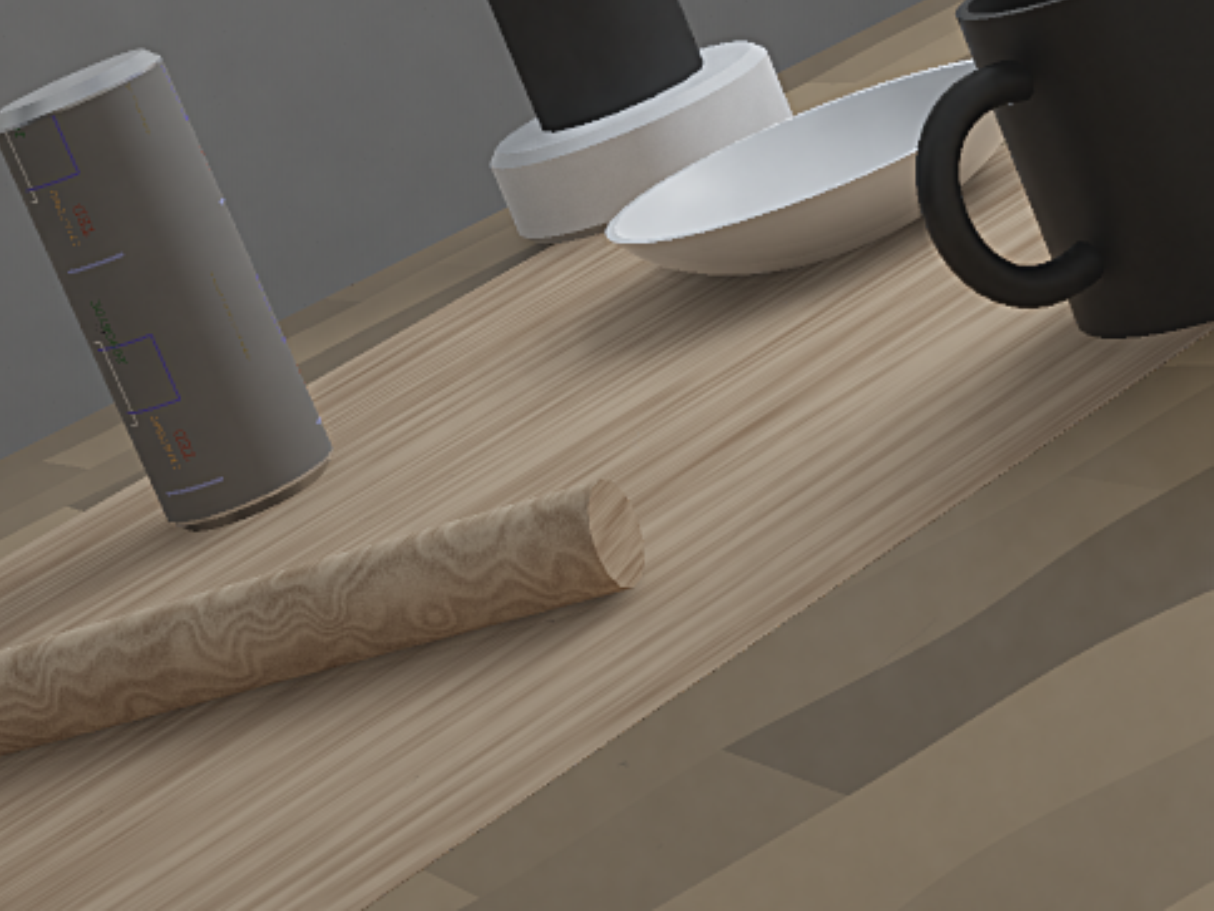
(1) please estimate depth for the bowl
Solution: ~105 cm.
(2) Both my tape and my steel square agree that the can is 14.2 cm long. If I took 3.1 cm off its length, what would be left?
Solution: 11.1 cm.
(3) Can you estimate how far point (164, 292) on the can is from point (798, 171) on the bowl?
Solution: ~23.2 cm.
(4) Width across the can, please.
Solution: ~5.3 cm.
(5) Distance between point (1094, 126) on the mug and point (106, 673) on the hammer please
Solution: ~27.3 cm.
